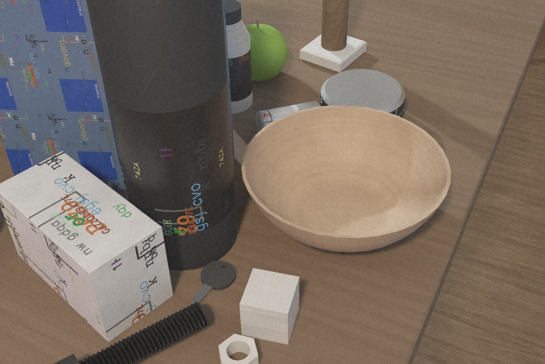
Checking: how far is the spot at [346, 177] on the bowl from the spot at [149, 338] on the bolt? They're about 24.7 centimetres apart.
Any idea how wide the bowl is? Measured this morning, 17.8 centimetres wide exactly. 17.8 centimetres
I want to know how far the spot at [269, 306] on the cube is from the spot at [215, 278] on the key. It comes to 8.2 centimetres.
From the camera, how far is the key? 58.4 centimetres from the camera.
